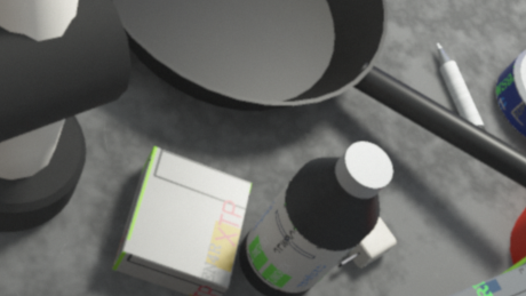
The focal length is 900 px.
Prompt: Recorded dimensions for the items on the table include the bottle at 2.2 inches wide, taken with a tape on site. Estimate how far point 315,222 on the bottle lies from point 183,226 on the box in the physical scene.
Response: 3.7 inches.

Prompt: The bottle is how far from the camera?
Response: 20.8 inches.

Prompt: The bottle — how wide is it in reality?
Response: 2.2 inches.

